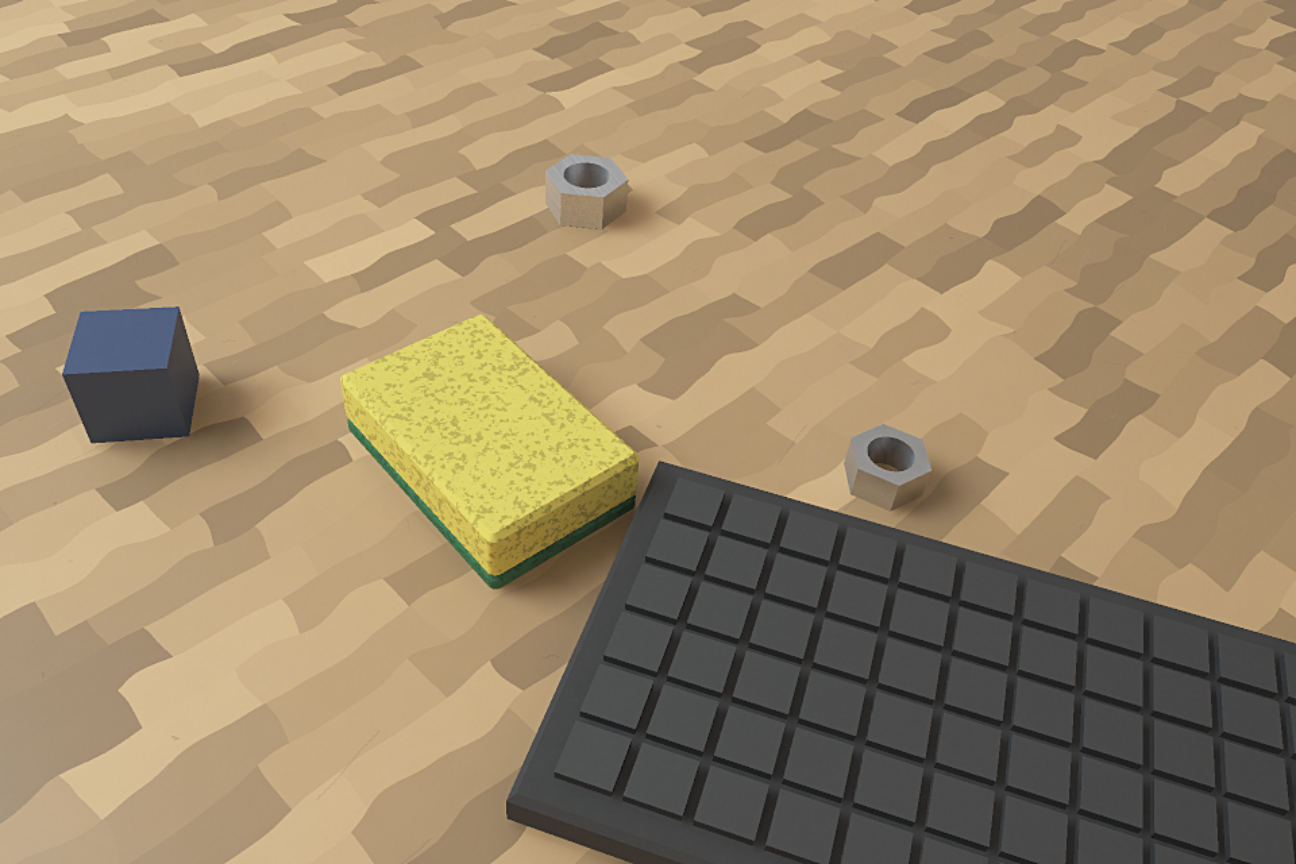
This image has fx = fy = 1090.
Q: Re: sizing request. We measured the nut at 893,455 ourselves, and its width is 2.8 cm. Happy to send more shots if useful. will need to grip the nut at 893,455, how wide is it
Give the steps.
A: Physical size = 2.8 cm (from the question)
Answer: 2.8 cm
